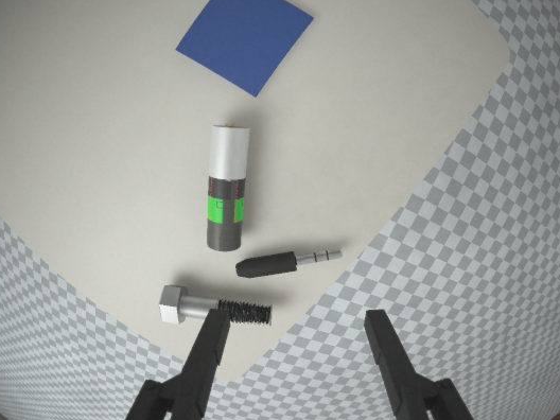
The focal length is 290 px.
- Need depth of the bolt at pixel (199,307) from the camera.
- Around 18.2 cm
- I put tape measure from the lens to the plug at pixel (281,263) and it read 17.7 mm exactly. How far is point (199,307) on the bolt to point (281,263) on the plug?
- Around 6.3 cm
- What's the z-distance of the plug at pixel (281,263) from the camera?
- 17.7 mm can't be right. It looks like about 17.7 cm.
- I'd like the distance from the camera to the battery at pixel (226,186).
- Around 15.4 cm
